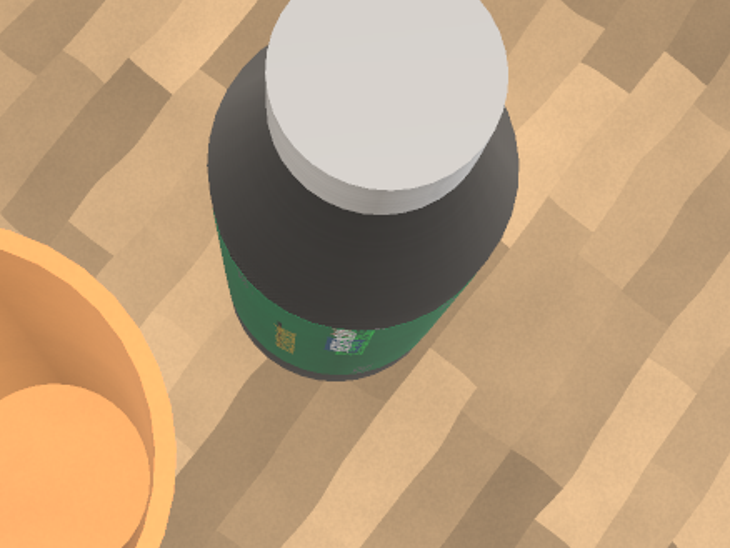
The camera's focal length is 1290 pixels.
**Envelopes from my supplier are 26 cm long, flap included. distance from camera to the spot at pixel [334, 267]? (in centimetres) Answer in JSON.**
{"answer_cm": 18.6}

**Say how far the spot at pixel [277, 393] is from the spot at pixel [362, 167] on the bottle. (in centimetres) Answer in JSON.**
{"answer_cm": 13.9}

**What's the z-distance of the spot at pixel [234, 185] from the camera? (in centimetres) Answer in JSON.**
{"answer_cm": 19}

